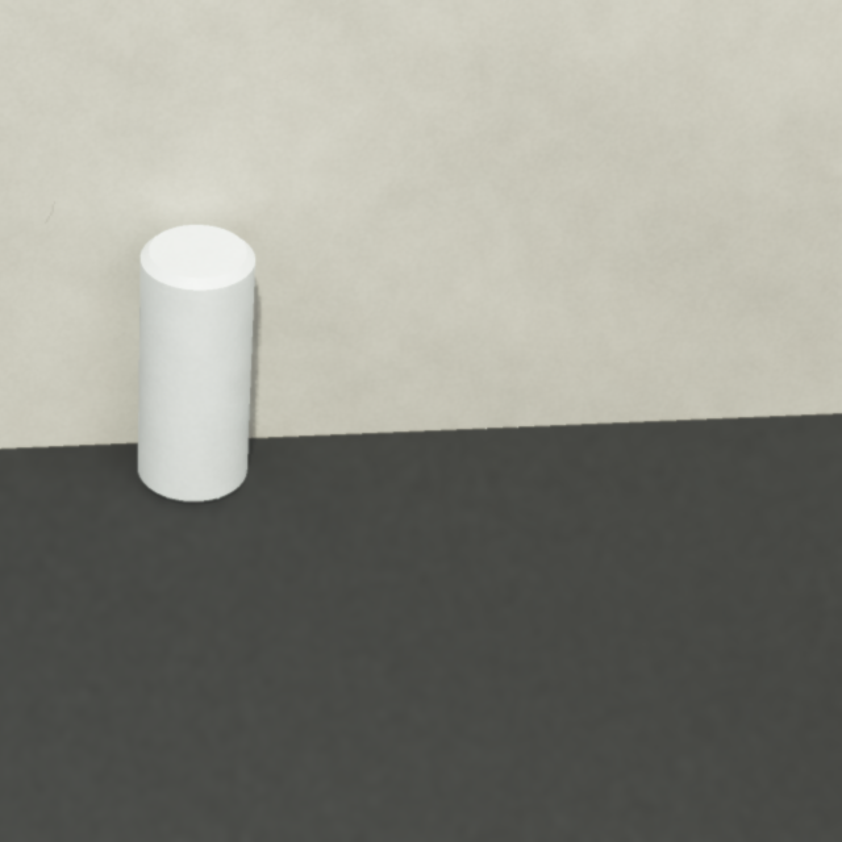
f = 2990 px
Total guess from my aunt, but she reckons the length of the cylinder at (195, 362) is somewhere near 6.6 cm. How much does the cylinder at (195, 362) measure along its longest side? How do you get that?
Distance ≈ 48.1 cm
Endpoints: (194, 502), (198, 225)
Apparent size = √((198 - 194)² + (502 - 225)²) = 277 px
Physical size = distance × apparent size / focal length = 48.1 × 277 / 2990 = 4.5 cm
